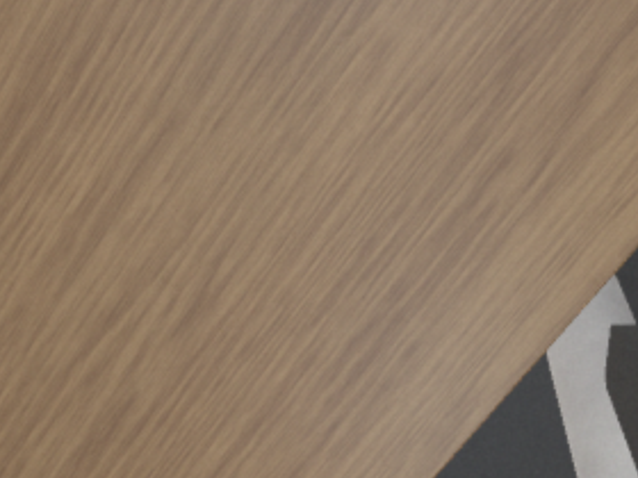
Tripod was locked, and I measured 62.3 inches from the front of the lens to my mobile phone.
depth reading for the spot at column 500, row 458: 44.9 inches
